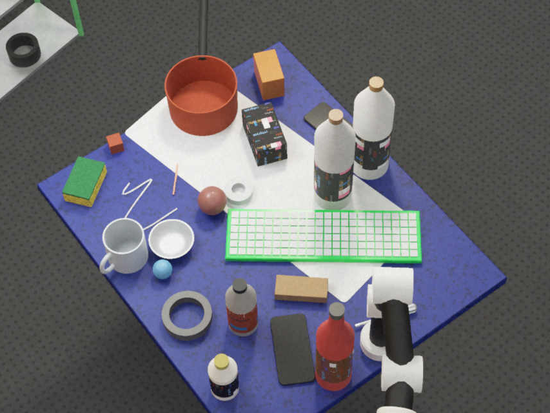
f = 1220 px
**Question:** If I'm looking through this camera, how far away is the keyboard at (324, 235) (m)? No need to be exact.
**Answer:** about 2.7m

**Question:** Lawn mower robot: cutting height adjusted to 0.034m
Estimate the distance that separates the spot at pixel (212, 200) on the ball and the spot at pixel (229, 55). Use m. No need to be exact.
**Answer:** about 1.2m

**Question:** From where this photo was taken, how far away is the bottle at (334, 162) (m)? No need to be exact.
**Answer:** about 2.6m

